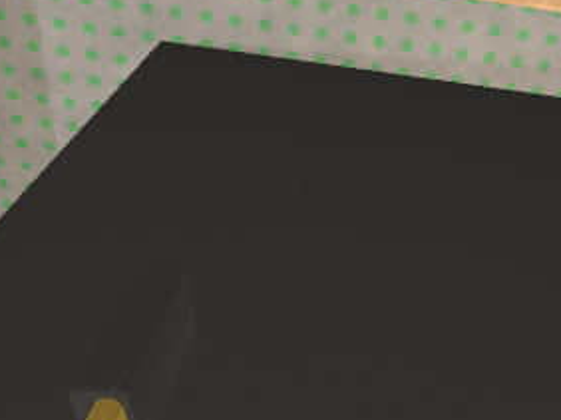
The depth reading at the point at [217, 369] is 51.8 centimetres.
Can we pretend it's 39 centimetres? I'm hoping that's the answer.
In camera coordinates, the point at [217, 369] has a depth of 51.8 centimetres.
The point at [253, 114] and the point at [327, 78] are 16.1 centimetres apart.
